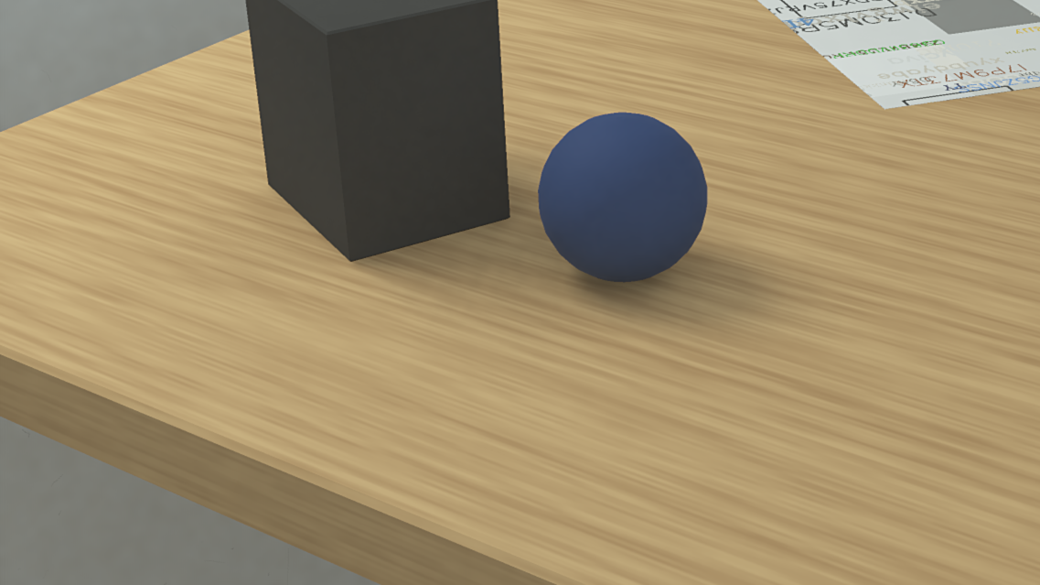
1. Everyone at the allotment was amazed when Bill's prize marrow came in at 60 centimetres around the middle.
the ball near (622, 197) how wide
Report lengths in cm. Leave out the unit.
5.5
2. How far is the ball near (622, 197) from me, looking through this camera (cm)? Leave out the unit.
57.7
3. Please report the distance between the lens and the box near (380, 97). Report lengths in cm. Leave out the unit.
61.2
